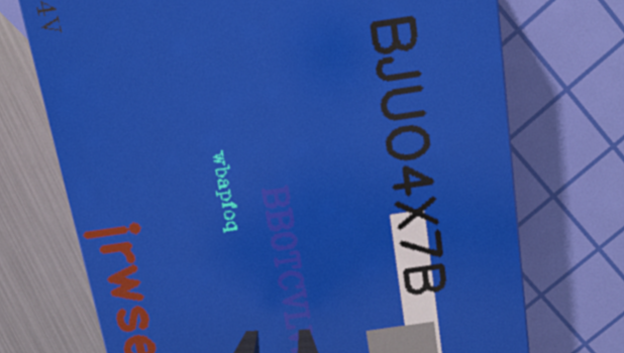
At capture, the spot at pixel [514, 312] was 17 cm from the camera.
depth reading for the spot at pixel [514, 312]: 17 cm
